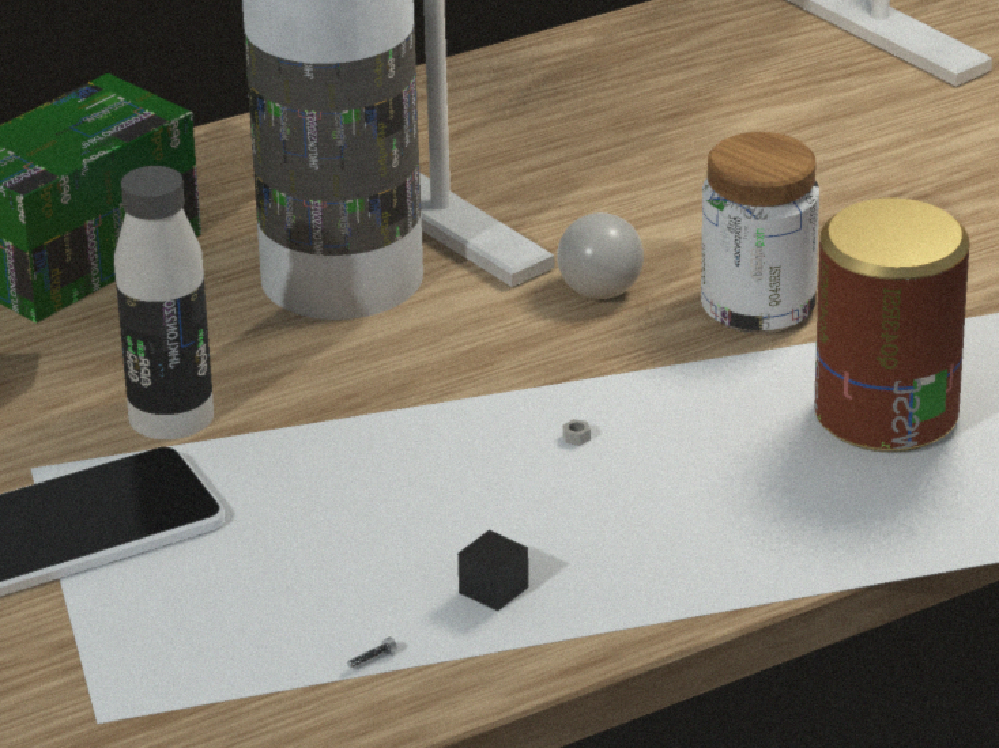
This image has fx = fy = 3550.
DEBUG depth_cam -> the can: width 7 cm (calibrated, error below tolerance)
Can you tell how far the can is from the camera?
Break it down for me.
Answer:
Physical size = 7.0 cm (from the question)
Edge pixels: (816, 322), (963, 328)
Size in pixels = sqrt((963 - 816)^2 + (328 - 322)^2) = 147 px
Depth = focal length * physical size / size in pixels = 3550 * 7.0 / 147 = 169.0 cm
